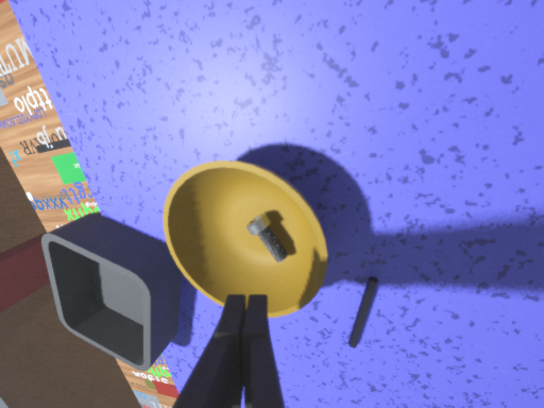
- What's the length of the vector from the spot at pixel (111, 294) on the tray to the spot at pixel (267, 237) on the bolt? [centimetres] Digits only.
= 17
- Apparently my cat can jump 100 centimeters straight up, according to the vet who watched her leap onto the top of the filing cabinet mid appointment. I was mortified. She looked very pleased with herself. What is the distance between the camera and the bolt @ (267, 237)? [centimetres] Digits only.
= 14
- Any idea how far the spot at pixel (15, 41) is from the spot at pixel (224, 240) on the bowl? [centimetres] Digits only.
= 17.3
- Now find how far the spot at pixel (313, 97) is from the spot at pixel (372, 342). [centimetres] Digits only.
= 13.9
